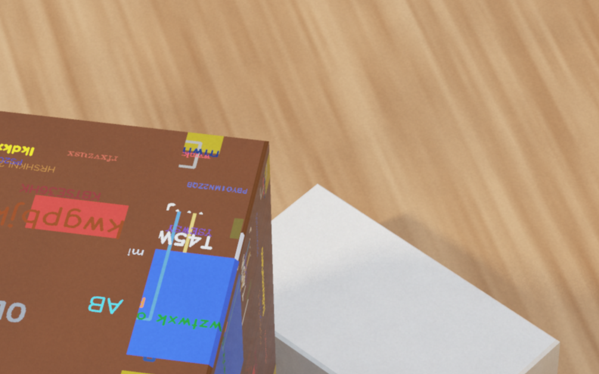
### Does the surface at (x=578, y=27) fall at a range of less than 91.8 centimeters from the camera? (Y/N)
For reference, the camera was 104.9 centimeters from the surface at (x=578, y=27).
N

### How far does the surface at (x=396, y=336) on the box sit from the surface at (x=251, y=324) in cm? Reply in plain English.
The segment joining the surface at (x=396, y=336) on the box and the surface at (x=251, y=324) has a length of 12.5 centimeters.

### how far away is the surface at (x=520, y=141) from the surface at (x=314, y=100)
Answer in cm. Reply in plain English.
A straight line from the surface at (x=314, y=100) to the surface at (x=520, y=141) would be 7.9 centimeters long.

